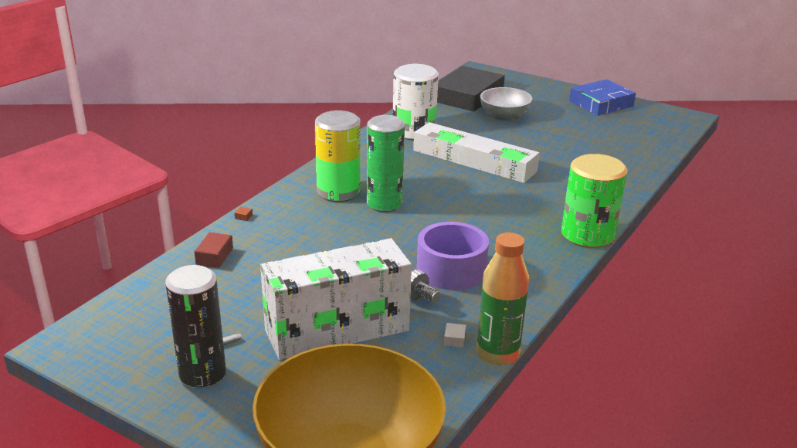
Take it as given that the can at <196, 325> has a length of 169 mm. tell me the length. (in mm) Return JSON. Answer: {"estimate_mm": 169}
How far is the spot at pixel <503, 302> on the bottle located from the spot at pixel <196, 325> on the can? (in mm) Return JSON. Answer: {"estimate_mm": 404}
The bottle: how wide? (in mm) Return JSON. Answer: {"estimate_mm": 59}
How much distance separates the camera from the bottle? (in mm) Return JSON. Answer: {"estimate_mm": 1199}
